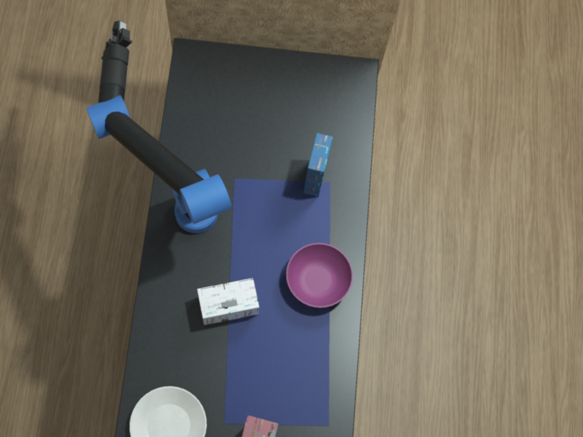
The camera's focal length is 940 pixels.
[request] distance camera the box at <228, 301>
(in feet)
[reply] 6.8 ft
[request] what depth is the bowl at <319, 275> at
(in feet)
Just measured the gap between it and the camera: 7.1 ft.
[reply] 7.1 ft
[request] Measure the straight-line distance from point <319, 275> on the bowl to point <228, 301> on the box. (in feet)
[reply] 0.8 ft
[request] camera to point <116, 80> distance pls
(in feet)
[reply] 7 ft
